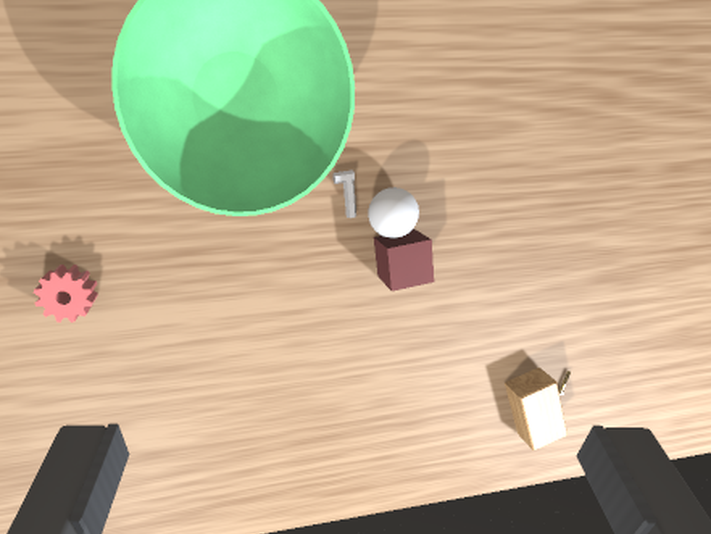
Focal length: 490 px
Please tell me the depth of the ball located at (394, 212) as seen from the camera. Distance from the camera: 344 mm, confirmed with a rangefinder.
344 mm

